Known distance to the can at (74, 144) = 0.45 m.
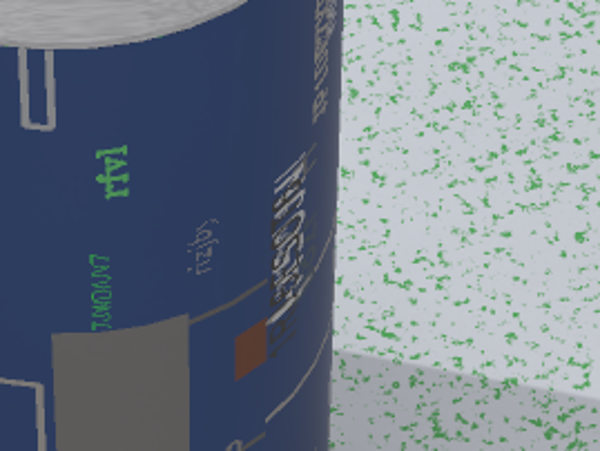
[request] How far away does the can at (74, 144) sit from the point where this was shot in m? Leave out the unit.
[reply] 0.45
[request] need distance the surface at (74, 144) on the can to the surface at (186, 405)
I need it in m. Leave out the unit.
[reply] 0.05
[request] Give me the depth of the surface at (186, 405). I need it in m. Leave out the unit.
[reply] 0.49
